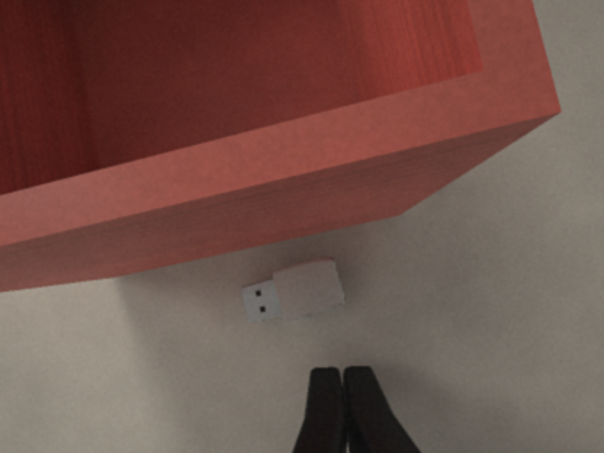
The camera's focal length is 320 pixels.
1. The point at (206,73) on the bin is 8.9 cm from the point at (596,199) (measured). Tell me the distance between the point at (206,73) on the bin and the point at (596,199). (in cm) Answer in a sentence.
A string stretched from the point at (206,73) on the bin to the point at (596,199) would measure 8.9 cm.
